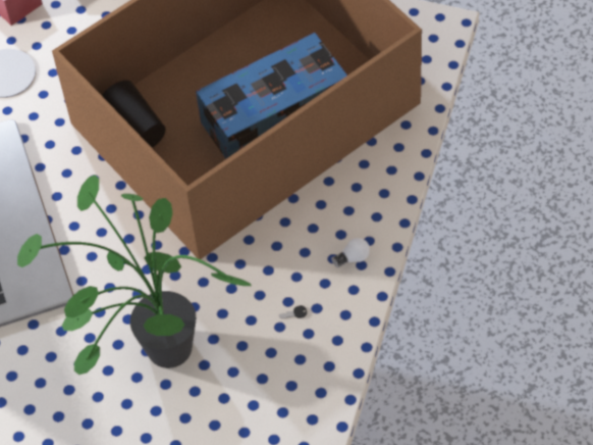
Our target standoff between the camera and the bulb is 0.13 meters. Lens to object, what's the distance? 2.47 meters.
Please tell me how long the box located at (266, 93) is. 0.2 meters.
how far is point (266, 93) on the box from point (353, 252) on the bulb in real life 0.26 meters.
